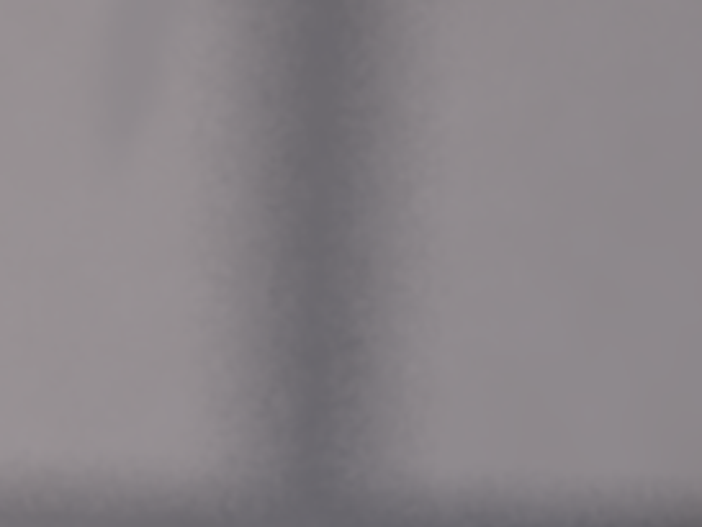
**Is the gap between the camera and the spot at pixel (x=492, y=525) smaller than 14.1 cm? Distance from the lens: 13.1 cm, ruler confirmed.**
yes

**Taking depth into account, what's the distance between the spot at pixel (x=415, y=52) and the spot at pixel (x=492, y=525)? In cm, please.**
roughly 4.9 cm

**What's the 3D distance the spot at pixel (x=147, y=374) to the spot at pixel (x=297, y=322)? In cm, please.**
roughly 1.6 cm

